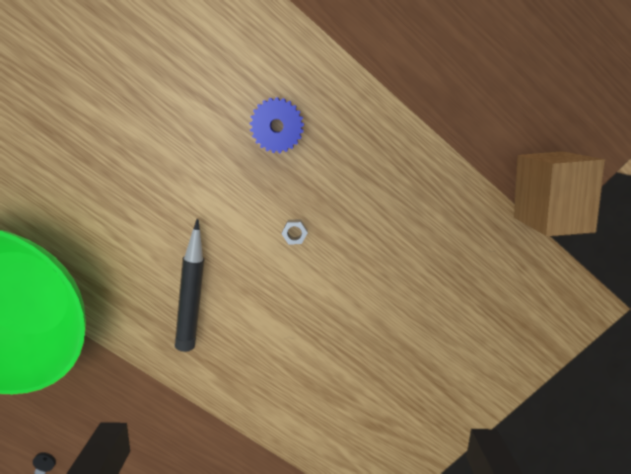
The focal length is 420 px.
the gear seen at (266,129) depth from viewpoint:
270 mm
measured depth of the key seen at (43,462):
365 mm
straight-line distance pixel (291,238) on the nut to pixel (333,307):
66 mm
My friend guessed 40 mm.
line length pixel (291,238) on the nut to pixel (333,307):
66 mm
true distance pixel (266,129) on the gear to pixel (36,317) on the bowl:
230 mm
